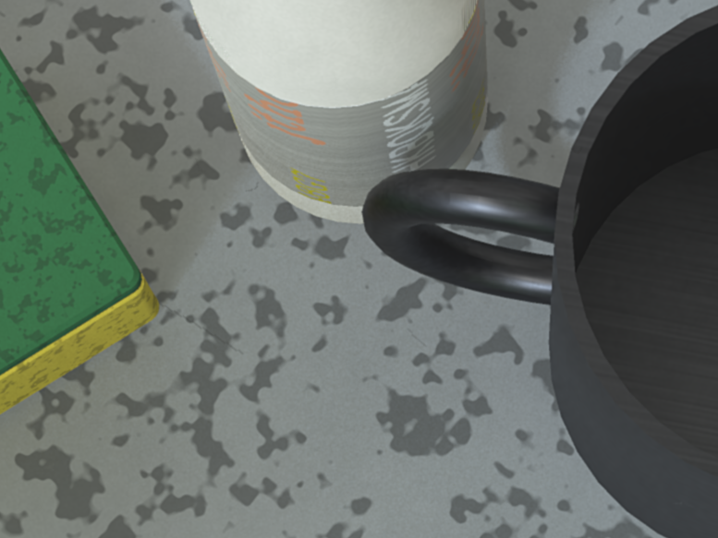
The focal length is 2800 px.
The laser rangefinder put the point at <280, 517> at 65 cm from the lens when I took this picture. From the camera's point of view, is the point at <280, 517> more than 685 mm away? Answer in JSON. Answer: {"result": false}
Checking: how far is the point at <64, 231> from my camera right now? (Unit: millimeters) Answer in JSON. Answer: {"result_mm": 627}
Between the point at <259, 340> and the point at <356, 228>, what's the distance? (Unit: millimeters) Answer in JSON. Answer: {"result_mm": 35}
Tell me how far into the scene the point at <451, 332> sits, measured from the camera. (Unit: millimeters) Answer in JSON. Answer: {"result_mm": 657}
